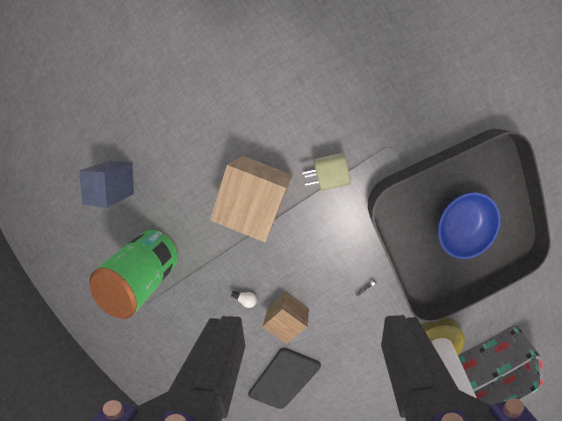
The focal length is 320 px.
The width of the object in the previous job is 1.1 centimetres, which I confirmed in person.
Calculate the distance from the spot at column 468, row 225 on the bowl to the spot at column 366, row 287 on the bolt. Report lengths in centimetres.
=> 15.2 centimetres.
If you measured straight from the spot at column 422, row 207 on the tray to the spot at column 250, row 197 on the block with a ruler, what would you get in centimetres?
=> 20 centimetres.
